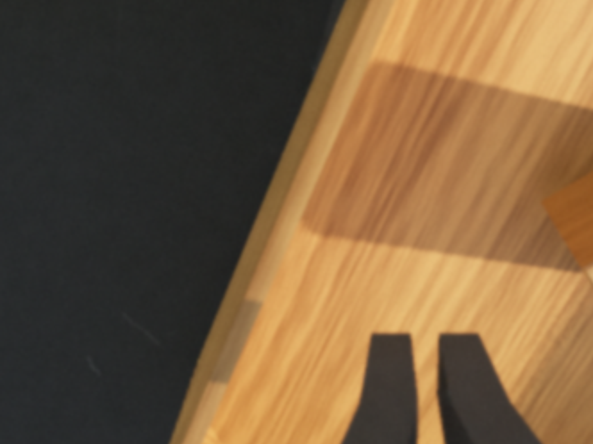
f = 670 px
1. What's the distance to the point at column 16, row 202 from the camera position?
19.4 cm
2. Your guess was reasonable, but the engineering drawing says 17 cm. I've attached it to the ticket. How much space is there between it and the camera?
17 cm
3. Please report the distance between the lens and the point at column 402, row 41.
14.1 cm
